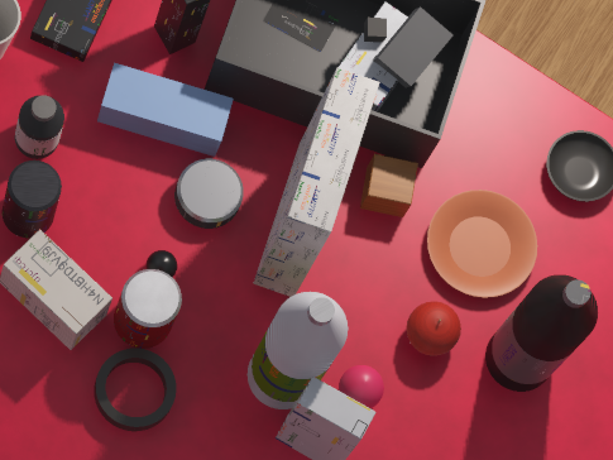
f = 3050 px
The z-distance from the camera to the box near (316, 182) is 3.61 m.
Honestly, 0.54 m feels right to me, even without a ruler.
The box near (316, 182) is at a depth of 3.61 m.
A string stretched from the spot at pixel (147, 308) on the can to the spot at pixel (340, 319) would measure 0.26 m.
